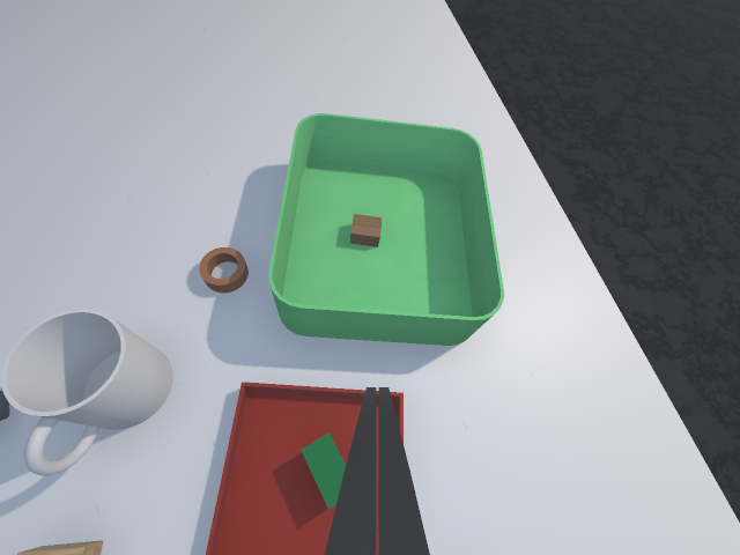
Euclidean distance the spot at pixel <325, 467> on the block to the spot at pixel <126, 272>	0.3 m
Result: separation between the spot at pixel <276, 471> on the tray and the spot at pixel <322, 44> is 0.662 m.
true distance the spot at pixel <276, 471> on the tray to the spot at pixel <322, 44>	0.662 m
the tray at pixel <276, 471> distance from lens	0.322 m
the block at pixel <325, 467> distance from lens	0.3 m
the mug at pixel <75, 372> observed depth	0.323 m
